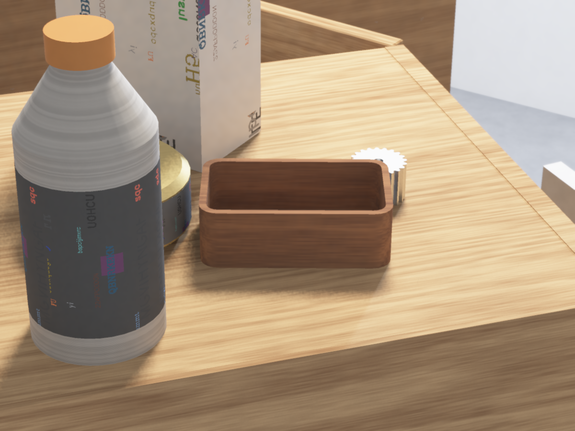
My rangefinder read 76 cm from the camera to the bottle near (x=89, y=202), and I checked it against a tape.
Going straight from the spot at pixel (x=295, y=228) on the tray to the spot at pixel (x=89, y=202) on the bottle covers 16.4 cm.
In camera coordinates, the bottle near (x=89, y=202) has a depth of 76 cm.
